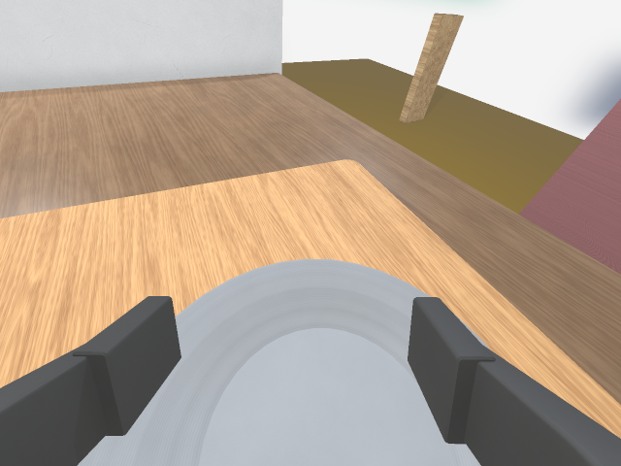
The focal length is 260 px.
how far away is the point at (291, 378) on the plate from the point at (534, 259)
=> 282 millimetres
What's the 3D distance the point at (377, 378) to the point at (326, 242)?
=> 130 millimetres
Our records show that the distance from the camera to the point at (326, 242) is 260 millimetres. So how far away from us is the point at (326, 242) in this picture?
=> 260 millimetres
